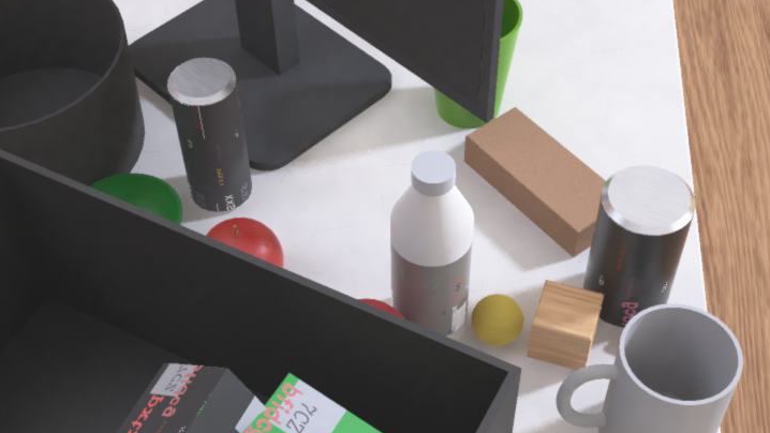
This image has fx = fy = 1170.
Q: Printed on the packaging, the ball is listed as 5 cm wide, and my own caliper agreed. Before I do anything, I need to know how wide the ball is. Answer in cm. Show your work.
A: Real span = 5.0 cm (as stated)
No estimate is needed, so the answer is 5.0 cm.
